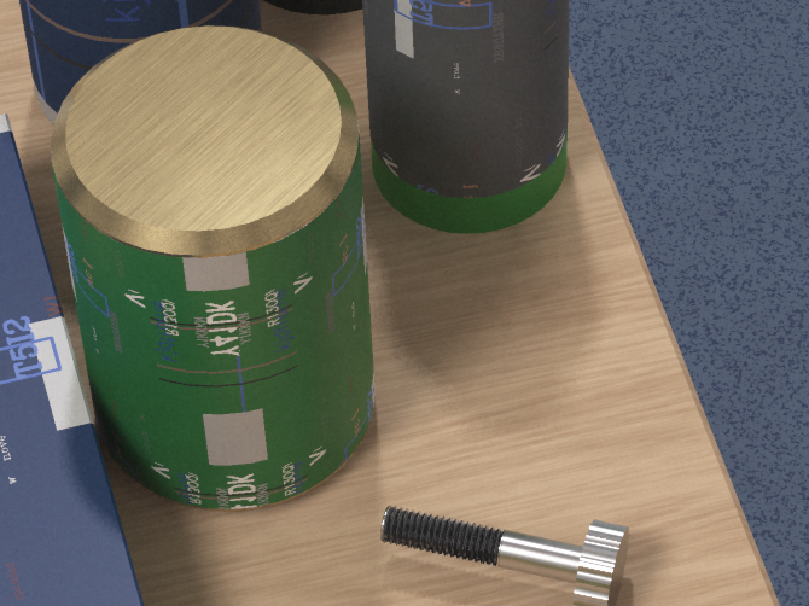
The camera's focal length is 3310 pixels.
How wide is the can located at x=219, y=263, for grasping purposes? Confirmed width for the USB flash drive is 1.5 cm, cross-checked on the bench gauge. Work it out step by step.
Distance from the camera ~ 80.8 cm
Edge pixels: (72, 284), (366, 252)
Span in pixels = sqrt((366 - 72)**2 + (284 - 252)**2) = 296 px
True span = distance from the camera * span in pixels / focal length = 80.8 * 296 / 3310 = 7.2 cm
